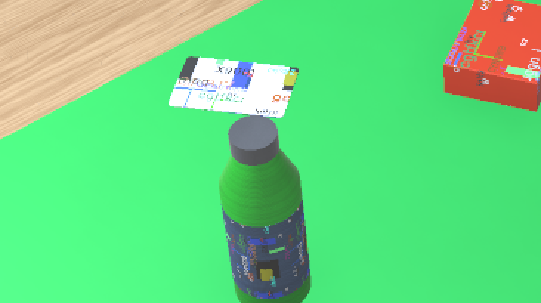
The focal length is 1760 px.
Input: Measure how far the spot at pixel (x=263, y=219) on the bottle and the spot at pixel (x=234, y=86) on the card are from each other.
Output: 23.7 centimeters
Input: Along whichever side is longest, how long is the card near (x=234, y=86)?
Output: 8.5 centimeters
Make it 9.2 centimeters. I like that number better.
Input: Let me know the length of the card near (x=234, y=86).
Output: 8.5 centimeters
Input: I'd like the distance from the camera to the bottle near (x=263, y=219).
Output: 107.4 centimeters
